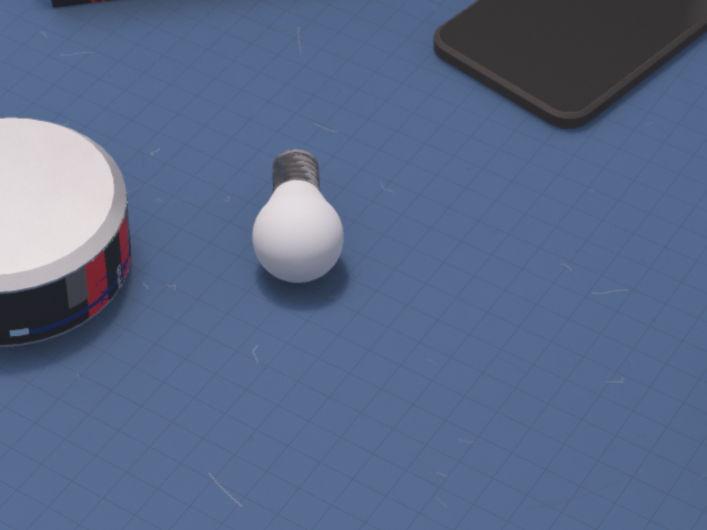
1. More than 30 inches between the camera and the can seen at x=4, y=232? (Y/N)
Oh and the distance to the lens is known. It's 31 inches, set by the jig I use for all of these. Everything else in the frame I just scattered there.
Y
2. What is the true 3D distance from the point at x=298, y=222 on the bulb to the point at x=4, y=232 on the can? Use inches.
4 inches
